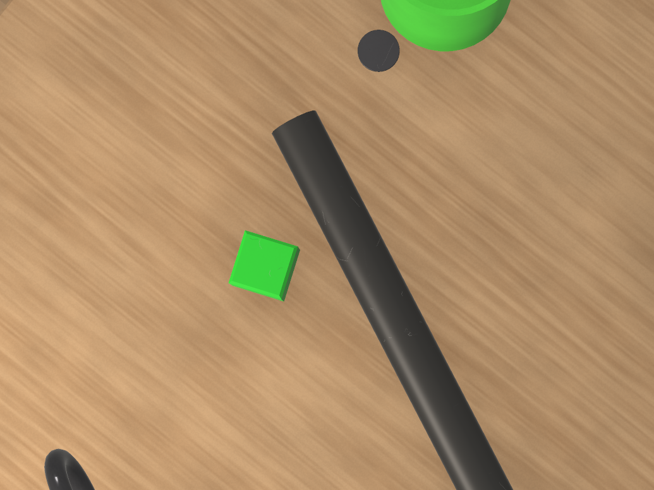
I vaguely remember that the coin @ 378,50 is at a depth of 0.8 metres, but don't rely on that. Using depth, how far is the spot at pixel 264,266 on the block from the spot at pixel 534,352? My estimate is 0.144 metres.
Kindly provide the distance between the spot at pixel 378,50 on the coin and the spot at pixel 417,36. About 0.029 metres, straight-line.
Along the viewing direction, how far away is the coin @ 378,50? 0.948 metres.
